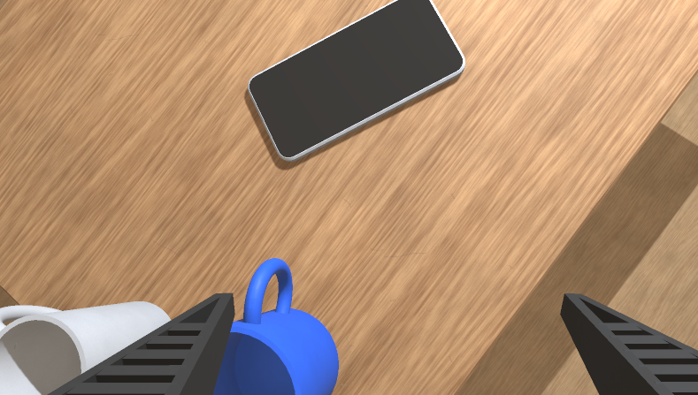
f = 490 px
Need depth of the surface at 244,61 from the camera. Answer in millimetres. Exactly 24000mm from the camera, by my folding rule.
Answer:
It looks closer to 398mm, so I'd double-check that 24000mm.
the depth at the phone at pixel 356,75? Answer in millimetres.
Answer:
About 373mm.
